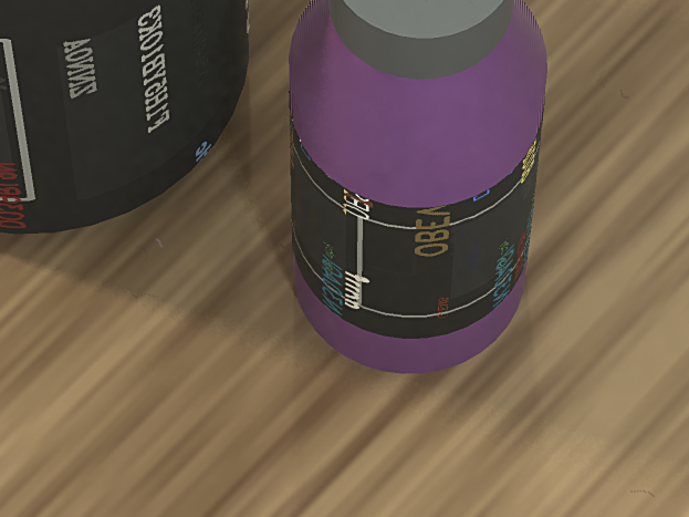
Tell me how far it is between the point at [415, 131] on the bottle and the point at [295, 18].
Close to 11.3 cm.
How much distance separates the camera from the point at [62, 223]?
Somewhere near 66.9 cm.
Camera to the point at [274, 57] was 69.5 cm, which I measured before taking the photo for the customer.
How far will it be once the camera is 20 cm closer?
That would be 49.5 cm.
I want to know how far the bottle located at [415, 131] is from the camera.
59.1 cm from the camera.
